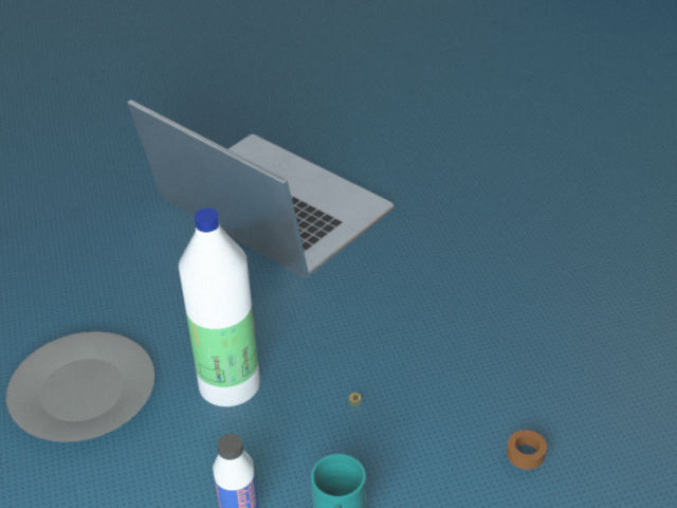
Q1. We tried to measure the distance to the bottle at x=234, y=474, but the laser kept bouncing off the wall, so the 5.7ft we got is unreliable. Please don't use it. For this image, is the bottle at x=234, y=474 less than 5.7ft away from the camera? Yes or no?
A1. yes

